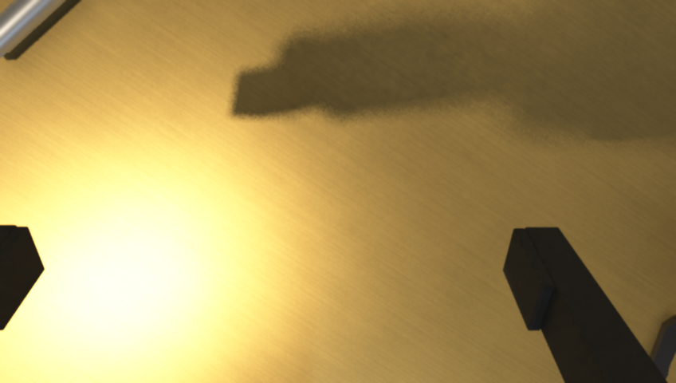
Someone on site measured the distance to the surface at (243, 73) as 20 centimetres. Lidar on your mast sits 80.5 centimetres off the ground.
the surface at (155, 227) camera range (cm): 21.7
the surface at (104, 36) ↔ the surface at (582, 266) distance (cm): 18.8
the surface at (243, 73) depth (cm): 20
